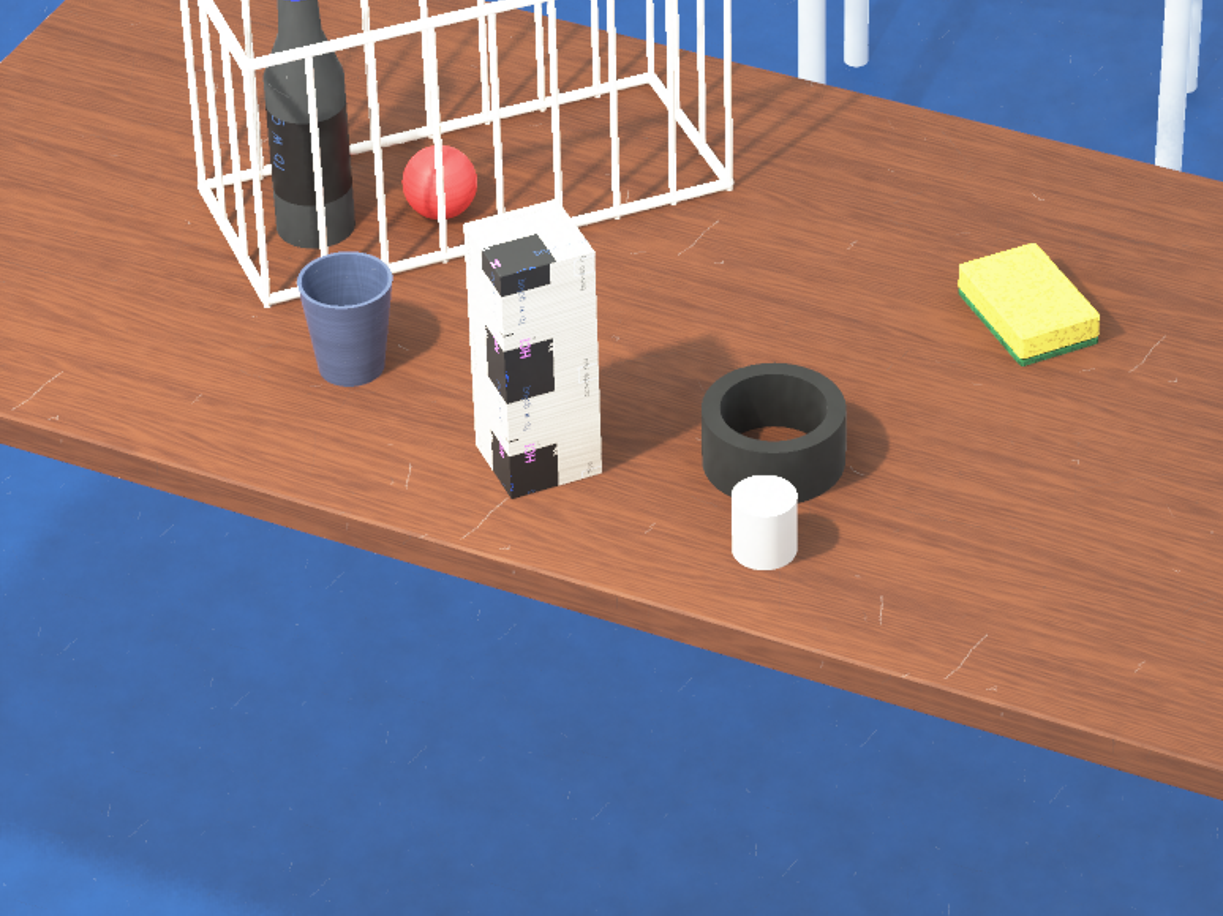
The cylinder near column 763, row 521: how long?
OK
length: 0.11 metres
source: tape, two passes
The answer is 0.11 metres.
